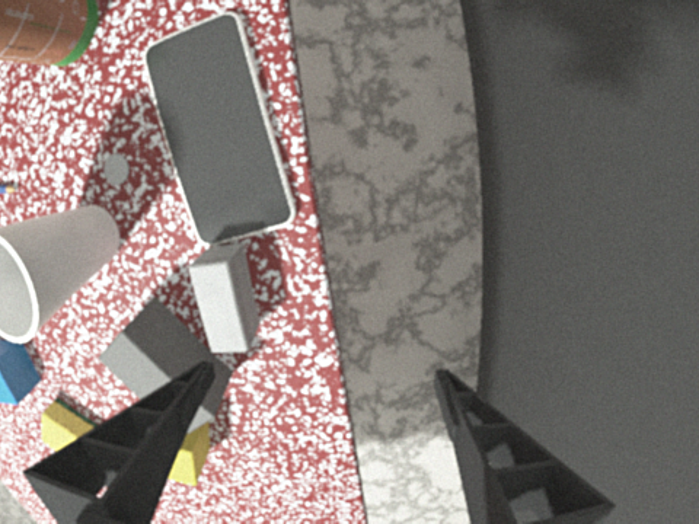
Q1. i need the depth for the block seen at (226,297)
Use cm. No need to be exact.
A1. 22 centimeters

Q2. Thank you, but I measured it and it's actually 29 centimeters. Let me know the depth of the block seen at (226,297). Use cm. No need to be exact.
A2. 29 centimeters

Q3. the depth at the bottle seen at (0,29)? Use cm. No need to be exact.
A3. 15 centimeters

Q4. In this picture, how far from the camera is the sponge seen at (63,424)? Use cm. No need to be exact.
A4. 38 centimeters

